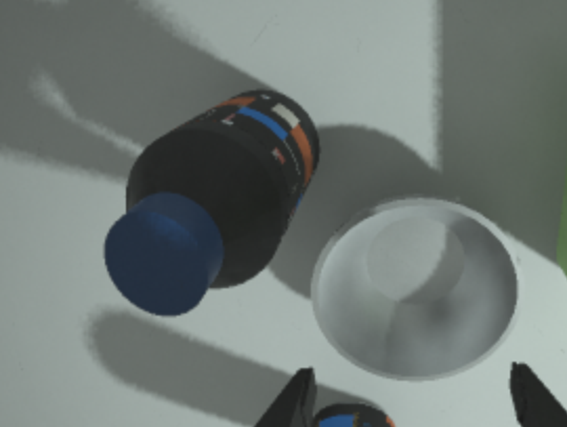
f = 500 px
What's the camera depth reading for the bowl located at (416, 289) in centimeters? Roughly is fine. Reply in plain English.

Maybe 23 cm.

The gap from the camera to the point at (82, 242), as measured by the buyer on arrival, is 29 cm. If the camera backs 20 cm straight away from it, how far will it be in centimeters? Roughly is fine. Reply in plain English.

Going by the figure you gave, it's 49 cm.

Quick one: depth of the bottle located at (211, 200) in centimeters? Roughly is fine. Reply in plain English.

14 cm from the camera.

